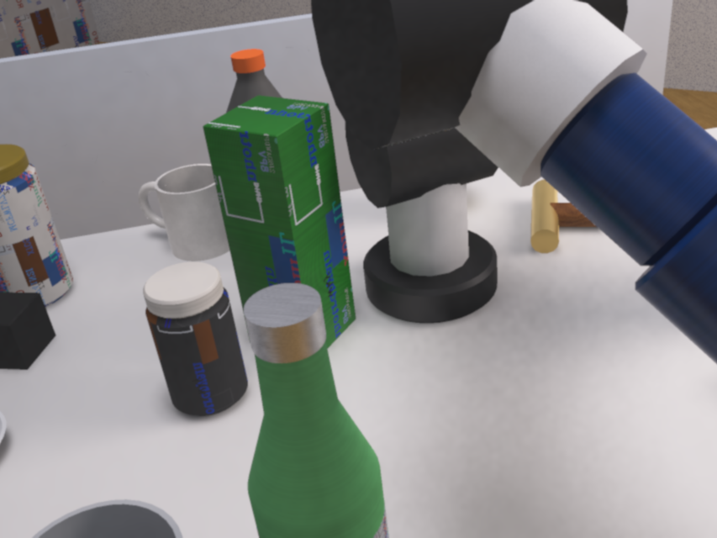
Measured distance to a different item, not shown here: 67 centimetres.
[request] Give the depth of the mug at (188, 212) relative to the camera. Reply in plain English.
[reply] Along the camera's viewing axis, the mug at (188, 212) is 77.4 centimetres out.
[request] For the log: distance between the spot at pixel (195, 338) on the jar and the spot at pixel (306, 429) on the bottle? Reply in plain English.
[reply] A string stretched from the spot at pixel (195, 338) on the jar to the spot at pixel (306, 429) on the bottle would measure 25.9 centimetres.
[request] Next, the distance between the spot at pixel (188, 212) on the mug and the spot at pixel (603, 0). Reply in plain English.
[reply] The direct distance between the spot at pixel (188, 212) on the mug and the spot at pixel (603, 0) works out to 54.6 centimetres.
